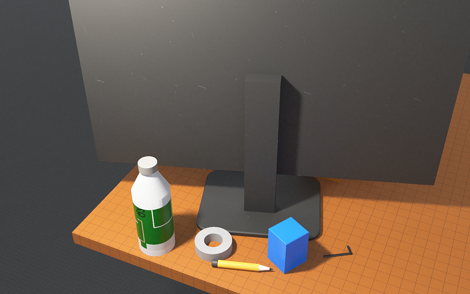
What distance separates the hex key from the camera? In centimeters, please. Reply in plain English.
I'd estimate 97.7 centimeters.
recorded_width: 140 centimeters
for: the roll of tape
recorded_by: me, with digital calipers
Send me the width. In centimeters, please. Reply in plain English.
140 centimeters can't be right. It looks like about 6.2 centimeters.
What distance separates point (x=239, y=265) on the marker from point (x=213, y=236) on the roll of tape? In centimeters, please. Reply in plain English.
roughly 7.9 centimeters
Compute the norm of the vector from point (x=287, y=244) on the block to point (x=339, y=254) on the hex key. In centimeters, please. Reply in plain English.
Around 11.9 centimeters, point to point.
